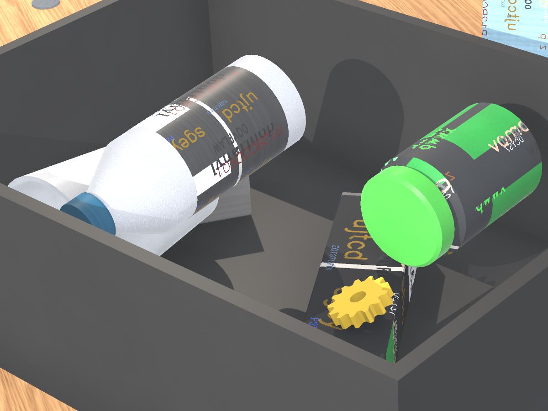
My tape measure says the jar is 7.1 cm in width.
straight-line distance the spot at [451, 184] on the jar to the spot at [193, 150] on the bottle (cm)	16.3
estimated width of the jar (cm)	7.1
